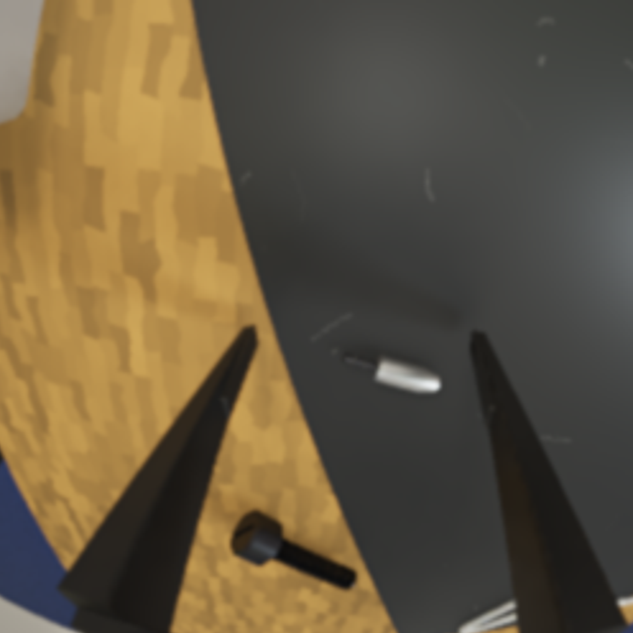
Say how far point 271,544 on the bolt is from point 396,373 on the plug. ~5.1 inches
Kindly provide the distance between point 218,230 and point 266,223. ~0.8 inches
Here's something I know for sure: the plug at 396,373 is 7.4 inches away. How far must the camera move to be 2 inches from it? 5.4 inches
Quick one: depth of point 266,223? ~6.7 inches
